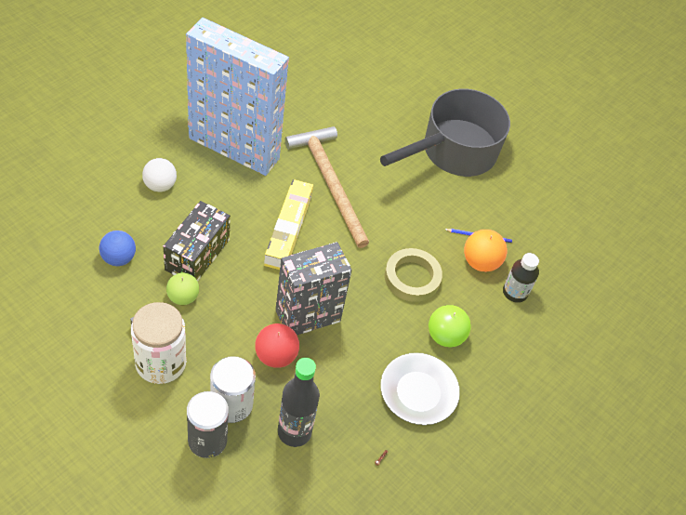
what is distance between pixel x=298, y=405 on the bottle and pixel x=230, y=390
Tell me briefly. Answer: It's about 12 cm.
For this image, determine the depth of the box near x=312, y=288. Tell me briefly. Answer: Roughly 162 cm from the viewpoint.
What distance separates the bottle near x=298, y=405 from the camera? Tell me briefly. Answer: That's 149 cm.
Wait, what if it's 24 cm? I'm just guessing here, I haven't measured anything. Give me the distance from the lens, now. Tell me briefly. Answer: Roughly 149 cm from the viewpoint.
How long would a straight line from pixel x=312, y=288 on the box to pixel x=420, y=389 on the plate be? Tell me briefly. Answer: Estimated: 28 cm.
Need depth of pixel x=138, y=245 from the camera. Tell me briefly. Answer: The depth is 181 cm.
